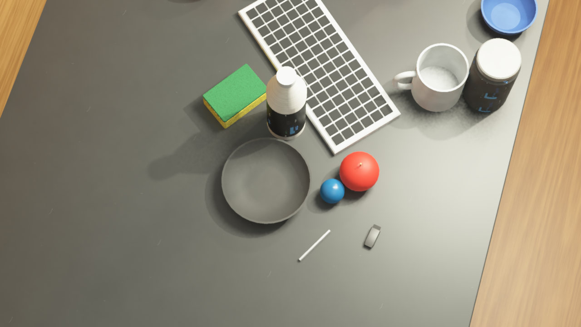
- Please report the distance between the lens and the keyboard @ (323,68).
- 6.5 feet
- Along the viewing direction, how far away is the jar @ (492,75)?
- 6 feet
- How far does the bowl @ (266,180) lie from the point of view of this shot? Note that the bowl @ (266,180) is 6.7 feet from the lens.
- 6.7 feet
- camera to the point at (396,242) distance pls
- 6.6 feet
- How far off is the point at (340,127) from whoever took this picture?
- 6.8 feet
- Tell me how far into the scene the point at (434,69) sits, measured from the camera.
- 6.9 feet
